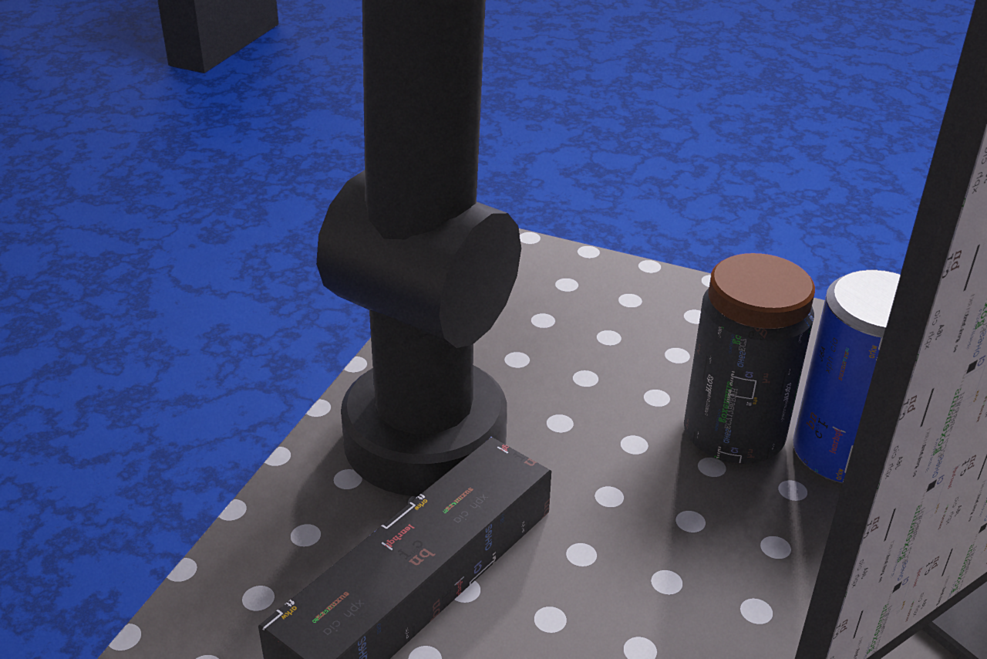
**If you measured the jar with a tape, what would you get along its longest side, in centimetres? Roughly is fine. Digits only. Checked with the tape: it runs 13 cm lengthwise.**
13

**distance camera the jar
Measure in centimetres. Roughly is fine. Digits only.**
66

